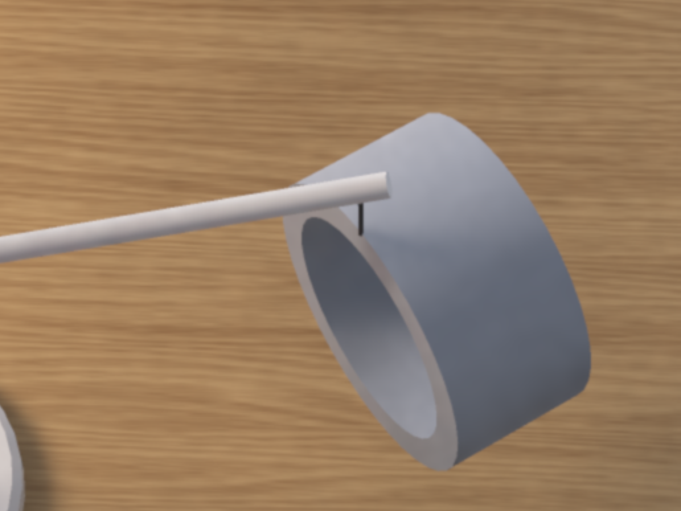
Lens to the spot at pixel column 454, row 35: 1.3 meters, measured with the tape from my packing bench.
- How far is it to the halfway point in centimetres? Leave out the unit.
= 65
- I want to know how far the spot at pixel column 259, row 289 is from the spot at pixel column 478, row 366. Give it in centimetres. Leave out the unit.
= 25.3
